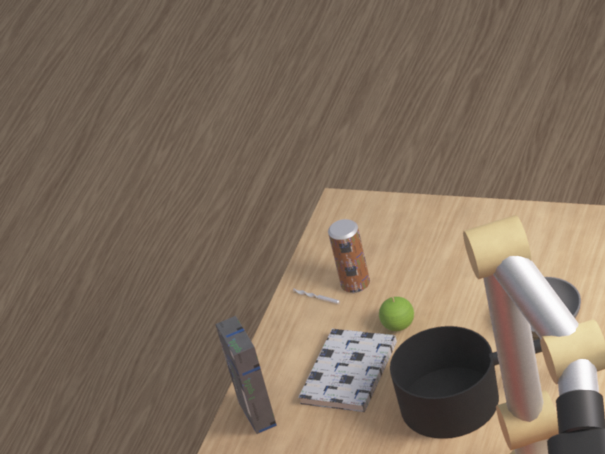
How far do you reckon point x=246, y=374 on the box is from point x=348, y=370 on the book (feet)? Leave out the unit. 0.7
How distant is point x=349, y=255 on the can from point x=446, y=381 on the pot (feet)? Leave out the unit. 1
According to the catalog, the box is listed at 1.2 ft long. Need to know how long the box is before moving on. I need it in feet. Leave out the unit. 1.2
